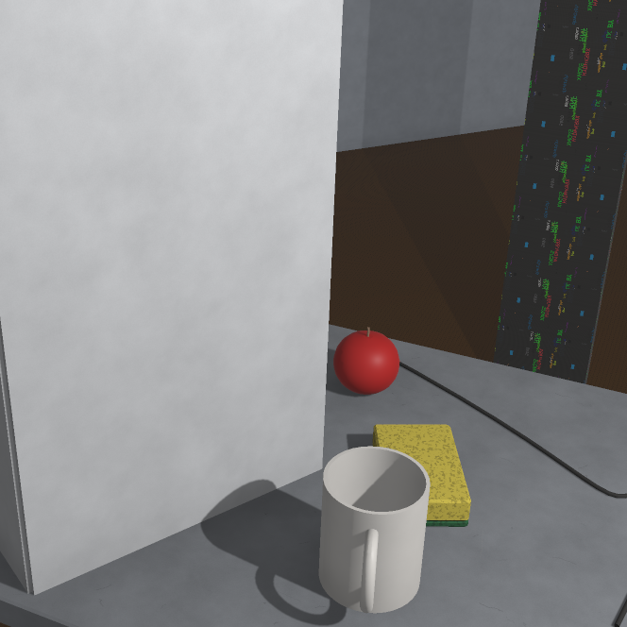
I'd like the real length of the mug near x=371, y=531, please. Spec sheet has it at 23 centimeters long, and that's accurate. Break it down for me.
Real span = 23.0 cm, as given
Answer: 23.0 cm
